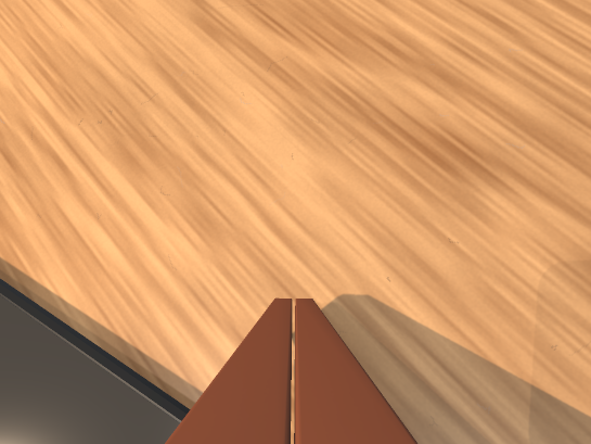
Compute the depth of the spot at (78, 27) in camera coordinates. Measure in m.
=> The spot at (78, 27) sits about 0.169 m away.
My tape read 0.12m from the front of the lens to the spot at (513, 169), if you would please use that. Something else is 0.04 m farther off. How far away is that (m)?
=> Going by the figure you gave, it's 0.16 m.
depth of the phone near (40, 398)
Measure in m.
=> That's 0.119 m.
